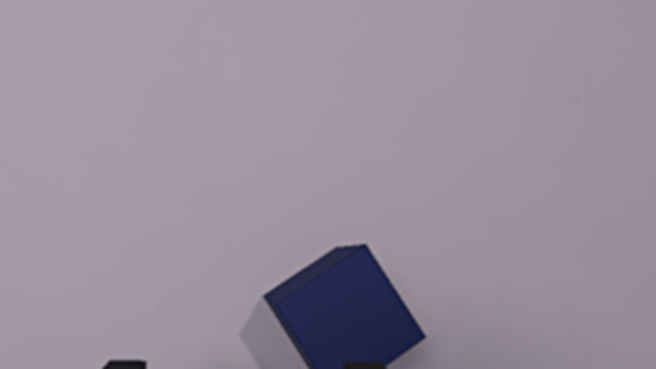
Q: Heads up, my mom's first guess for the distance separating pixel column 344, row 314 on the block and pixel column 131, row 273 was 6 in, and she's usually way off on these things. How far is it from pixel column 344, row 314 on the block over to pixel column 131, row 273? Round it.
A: roughly 4 in
